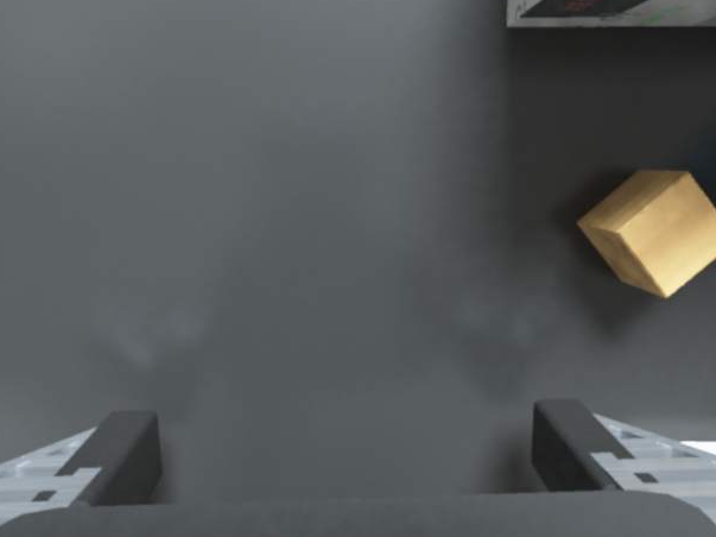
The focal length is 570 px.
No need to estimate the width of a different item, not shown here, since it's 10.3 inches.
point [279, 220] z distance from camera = 4.4 inches
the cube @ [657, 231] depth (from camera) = 4 inches
